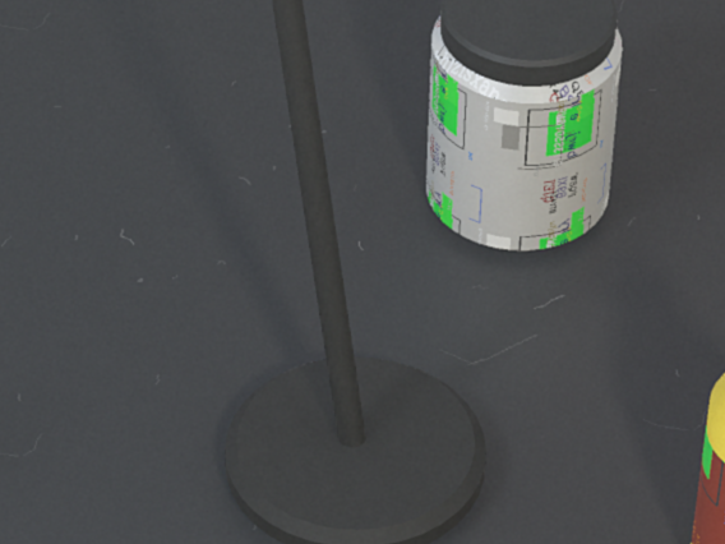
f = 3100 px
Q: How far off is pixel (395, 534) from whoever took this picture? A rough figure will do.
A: It's roughly 1.3 m from the lens.
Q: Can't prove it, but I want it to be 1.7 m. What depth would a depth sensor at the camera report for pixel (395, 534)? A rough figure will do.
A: Depth: 1.3 m.
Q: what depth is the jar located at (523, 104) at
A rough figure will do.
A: 1.4 m from the camera.
